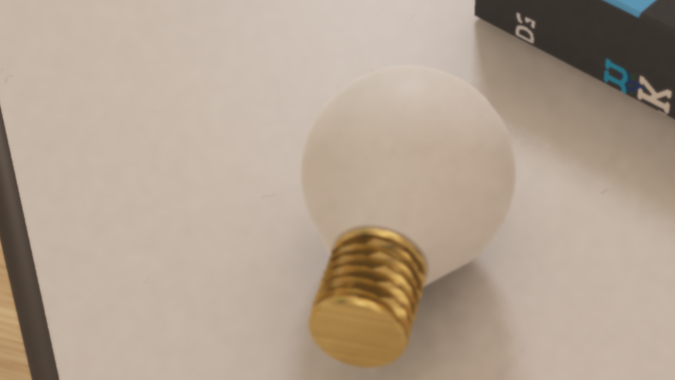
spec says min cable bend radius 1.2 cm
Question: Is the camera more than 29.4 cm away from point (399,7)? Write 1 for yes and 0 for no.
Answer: 1

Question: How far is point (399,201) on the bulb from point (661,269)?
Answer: 5.8 cm

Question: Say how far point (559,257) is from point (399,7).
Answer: 7.9 cm

